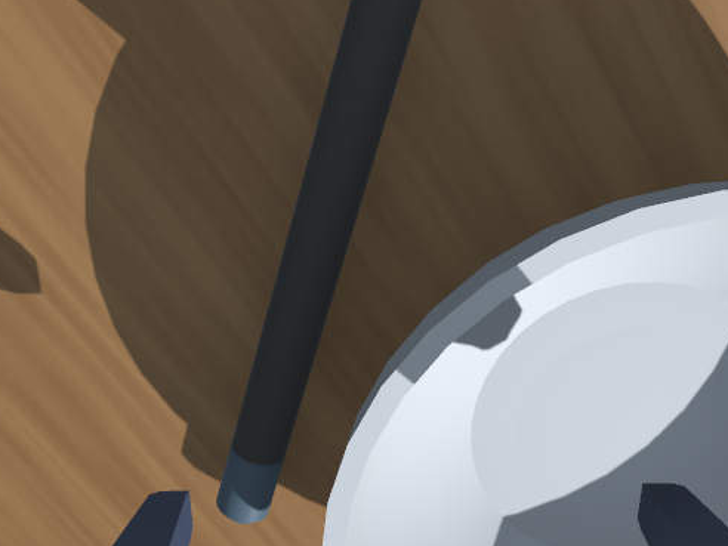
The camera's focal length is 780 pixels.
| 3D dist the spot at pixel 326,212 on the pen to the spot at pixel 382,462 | 1.5 in. |
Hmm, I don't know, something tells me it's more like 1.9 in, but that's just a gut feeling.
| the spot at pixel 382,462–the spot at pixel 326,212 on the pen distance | 1.5 in. |
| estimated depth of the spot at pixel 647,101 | 4.7 in. |
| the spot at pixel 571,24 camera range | 4.6 in. |
